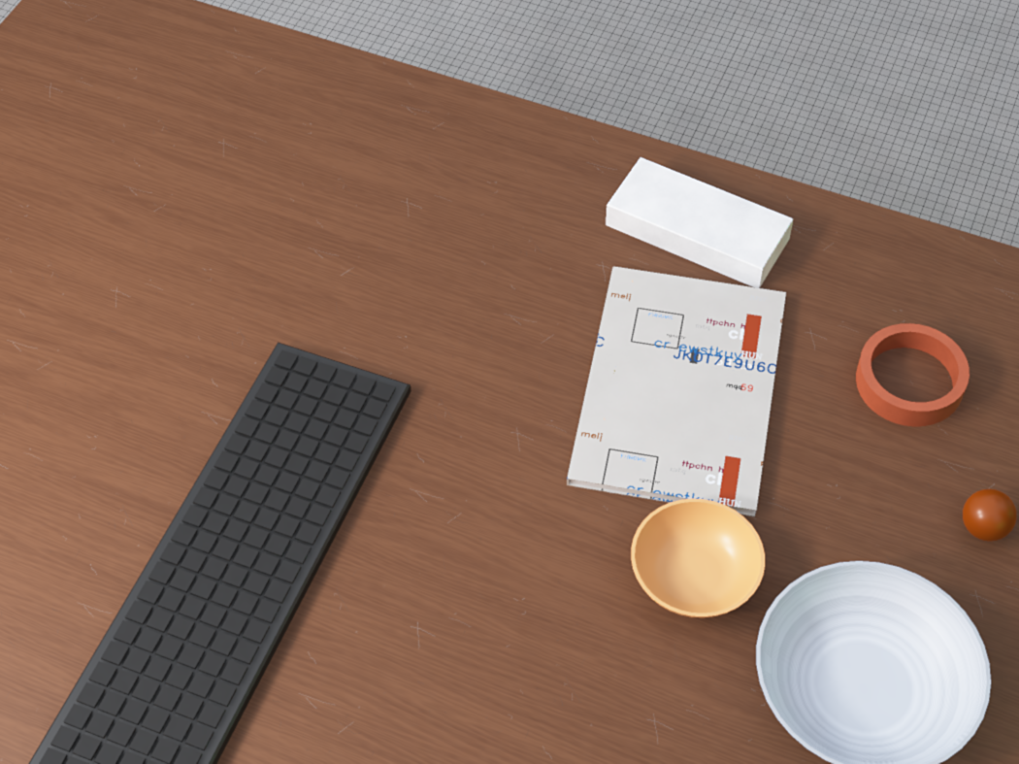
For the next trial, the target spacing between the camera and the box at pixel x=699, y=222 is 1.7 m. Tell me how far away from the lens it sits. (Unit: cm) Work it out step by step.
Actual size: about 16.5 cm
Endpoints: (618, 188), (778, 255)
Size in pixels = sqrt((778 - 618)^2 + (255 - 188)^2) = 173 px
Focal length: about 1600 px
Distance = focal length * actual size / size in pixels = 1600 * 16.5 / 173 = 152.6 cm
